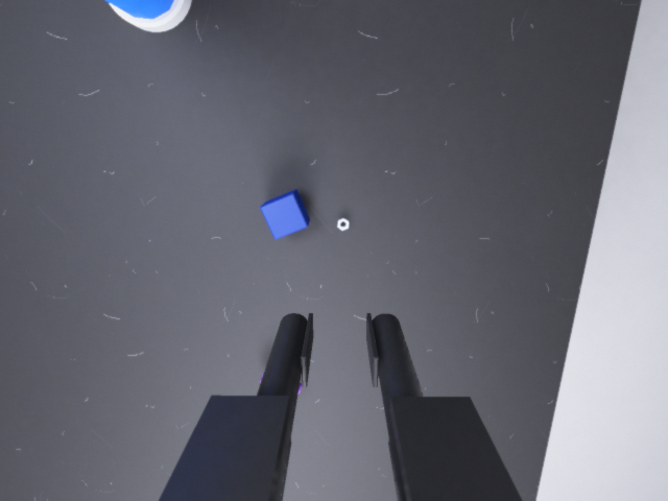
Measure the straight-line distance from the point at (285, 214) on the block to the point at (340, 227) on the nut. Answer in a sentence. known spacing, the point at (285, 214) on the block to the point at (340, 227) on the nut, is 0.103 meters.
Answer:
It comes to 0.103 meters.
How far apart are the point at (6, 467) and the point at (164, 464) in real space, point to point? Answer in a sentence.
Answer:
It comes to 0.343 meters.
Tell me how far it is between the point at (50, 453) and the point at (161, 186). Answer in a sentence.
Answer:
It comes to 0.646 meters.
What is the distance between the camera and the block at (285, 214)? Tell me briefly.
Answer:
0.563 meters from the camera.
